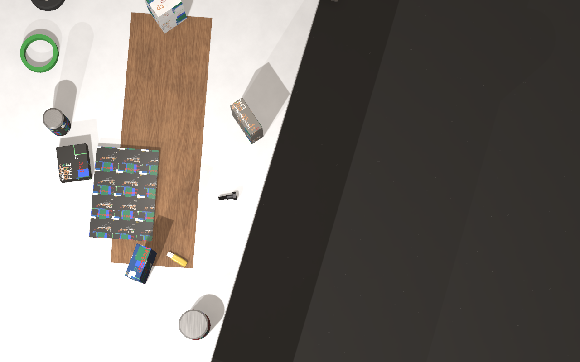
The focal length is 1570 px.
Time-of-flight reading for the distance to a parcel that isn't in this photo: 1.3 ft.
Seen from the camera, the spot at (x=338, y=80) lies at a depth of 16 ft.
